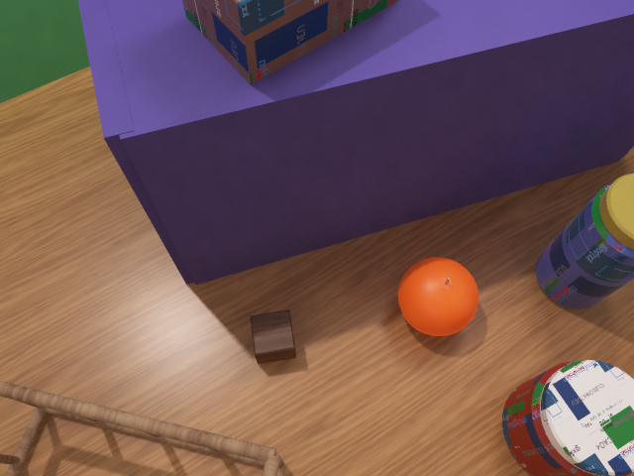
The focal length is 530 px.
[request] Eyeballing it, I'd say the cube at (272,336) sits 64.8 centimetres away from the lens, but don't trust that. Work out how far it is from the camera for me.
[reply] It's about 46.7 centimetres away.
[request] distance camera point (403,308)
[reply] I'd estimate 47.9 centimetres.
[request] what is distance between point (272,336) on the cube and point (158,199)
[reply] Approximately 16.3 centimetres.
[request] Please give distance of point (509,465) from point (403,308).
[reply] It's about 16.1 centimetres.
